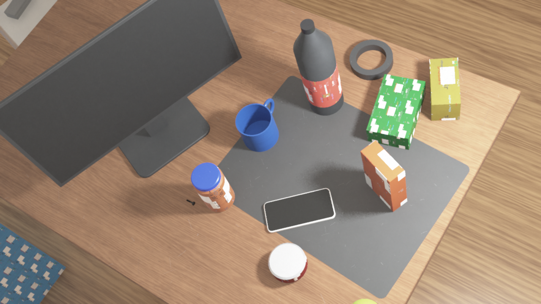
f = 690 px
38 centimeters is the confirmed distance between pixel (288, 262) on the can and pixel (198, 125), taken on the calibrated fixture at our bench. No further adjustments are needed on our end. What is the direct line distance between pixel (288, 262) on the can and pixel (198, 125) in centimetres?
38
